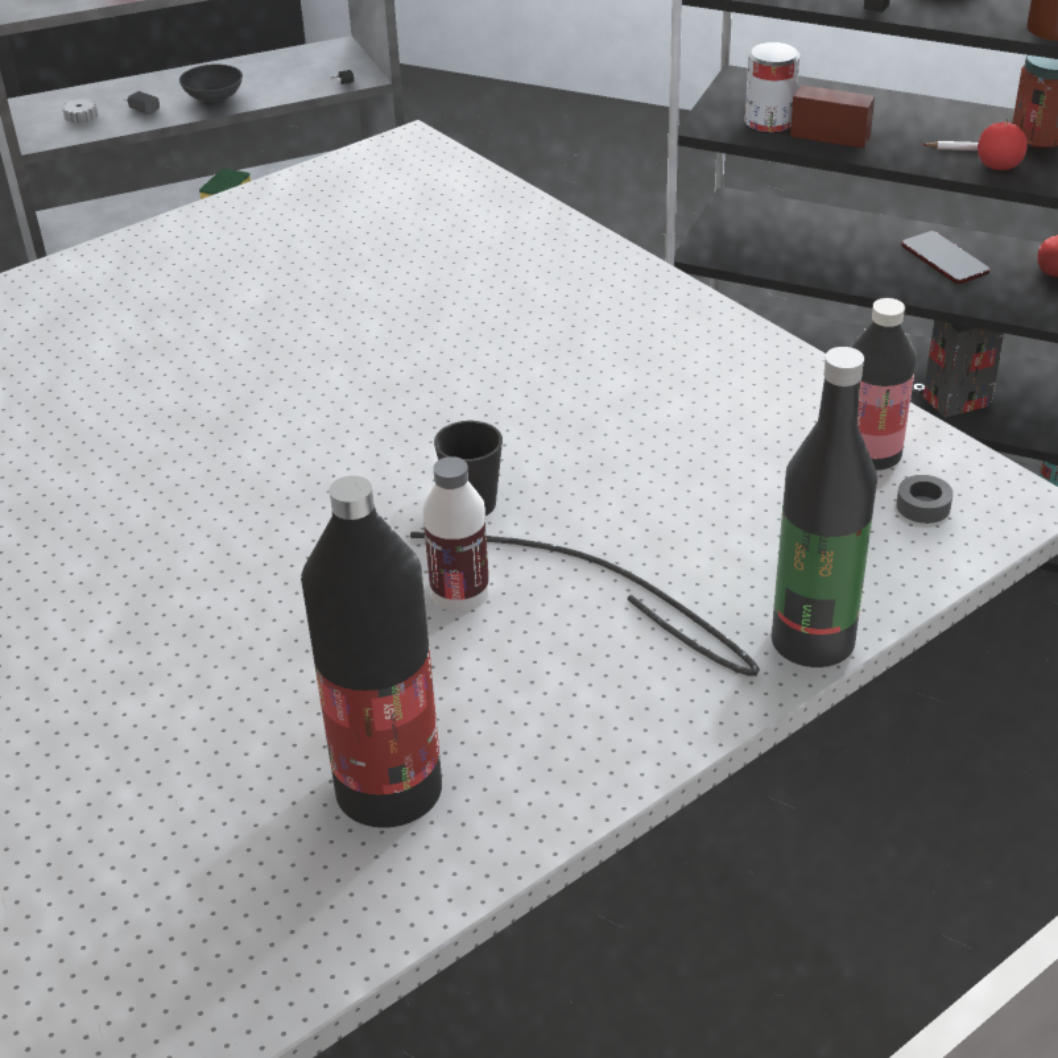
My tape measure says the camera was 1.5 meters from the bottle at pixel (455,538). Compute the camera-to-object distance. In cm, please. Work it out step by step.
Depth = 150.0 cm, as given
So the depth is 150.0 cm.
